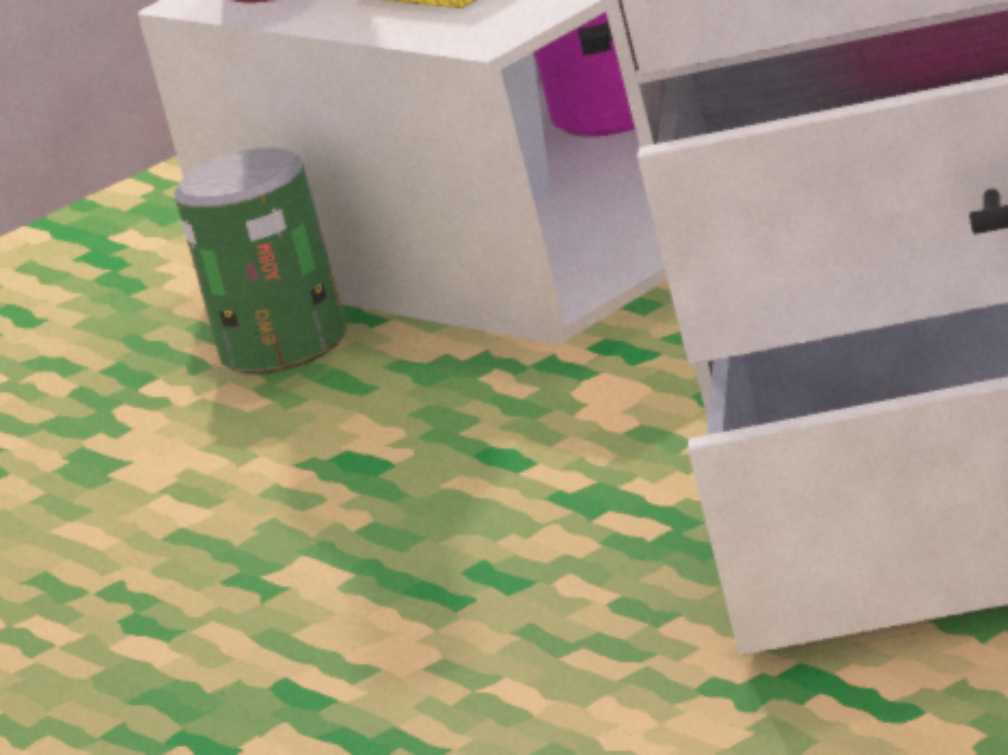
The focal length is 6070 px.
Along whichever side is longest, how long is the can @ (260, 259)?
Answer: 0.12 m
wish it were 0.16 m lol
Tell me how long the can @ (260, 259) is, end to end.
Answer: 0.12 m
